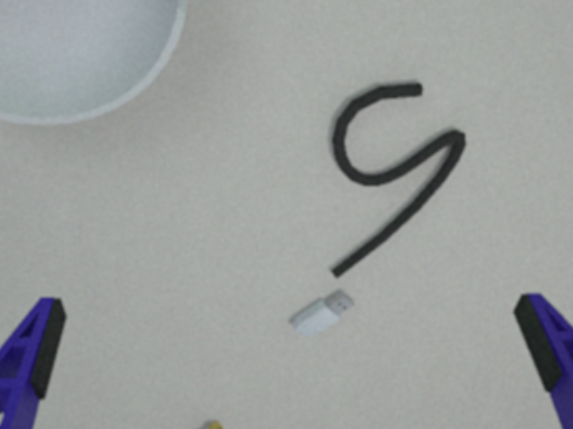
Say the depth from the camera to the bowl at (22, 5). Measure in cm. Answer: 20.5 cm
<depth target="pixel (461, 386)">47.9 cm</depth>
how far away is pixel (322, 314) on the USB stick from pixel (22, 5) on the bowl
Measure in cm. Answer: 23.2 cm
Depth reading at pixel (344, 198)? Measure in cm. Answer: 31.5 cm
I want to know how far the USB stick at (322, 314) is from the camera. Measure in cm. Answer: 36.2 cm
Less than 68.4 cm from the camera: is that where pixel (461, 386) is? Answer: yes
